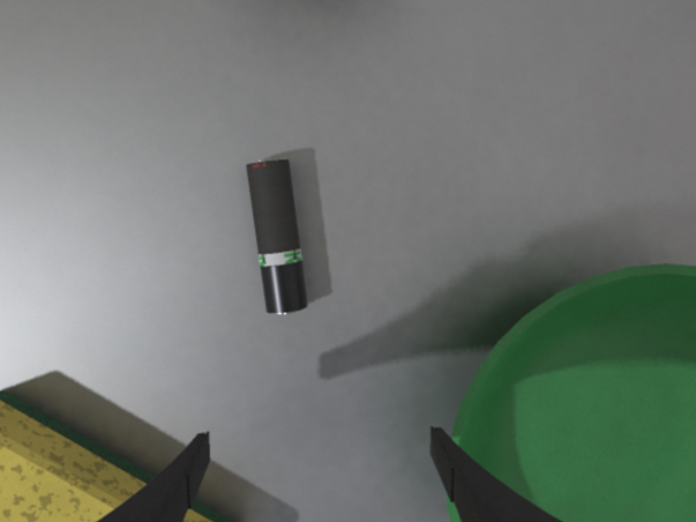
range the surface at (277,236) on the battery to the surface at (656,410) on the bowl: 0.151 meters
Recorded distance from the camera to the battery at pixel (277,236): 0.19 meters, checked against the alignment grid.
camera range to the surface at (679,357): 0.213 meters
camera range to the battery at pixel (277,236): 0.19 meters
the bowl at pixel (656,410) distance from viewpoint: 0.217 meters
